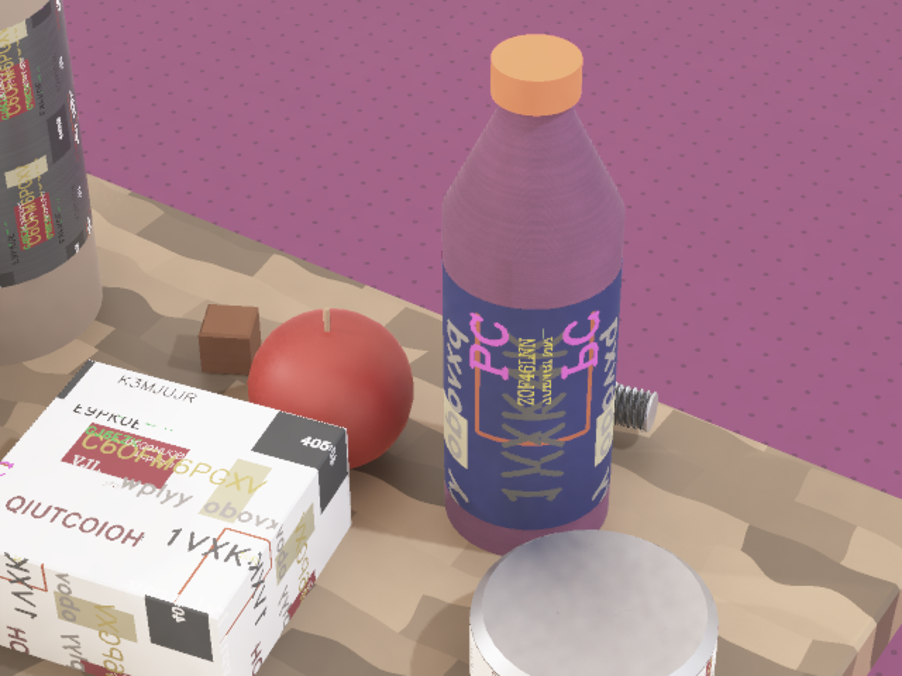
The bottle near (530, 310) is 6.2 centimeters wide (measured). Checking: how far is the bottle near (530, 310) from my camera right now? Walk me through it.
Real size ≈ 6.2 cm (from the question)
Opposite edges: (442, 295), (620, 294)
Size in the image = √((620 - 442)² + (295 - 294)²) = 178 px
Focal length ≈ 2080 px
Distance = focal length · real size / size in the image = 2080 · 6.2 / 178 = 72.4 cm
